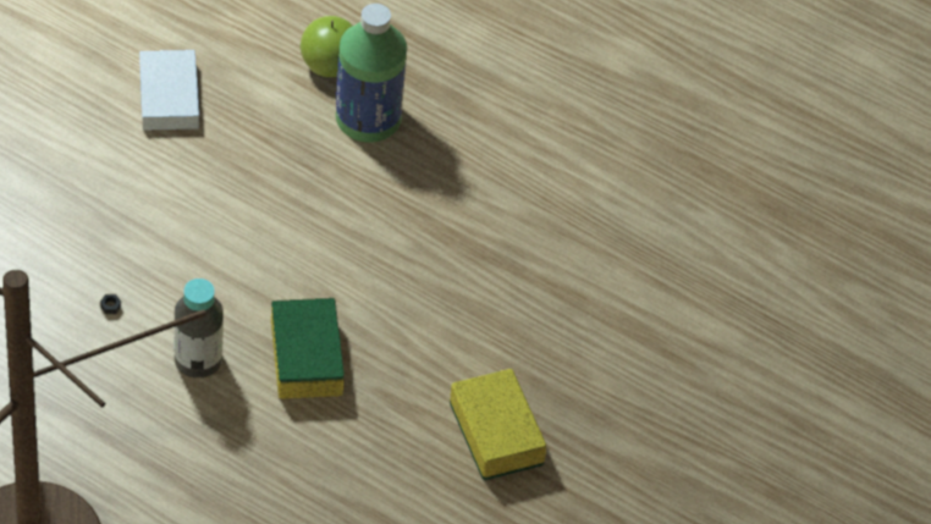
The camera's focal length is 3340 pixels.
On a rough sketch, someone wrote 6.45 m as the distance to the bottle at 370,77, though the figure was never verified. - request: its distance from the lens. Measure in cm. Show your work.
True size: about 6.8 cm
Endpoints: (339, 70), (404, 75)
Size in pixels = sqrt((404 - 339)^2 + (75 - 70)^2) = 65 px
Depth = focal length * true size / size in pixels = 3340 * 6.8 / 65 = 349.4 cm
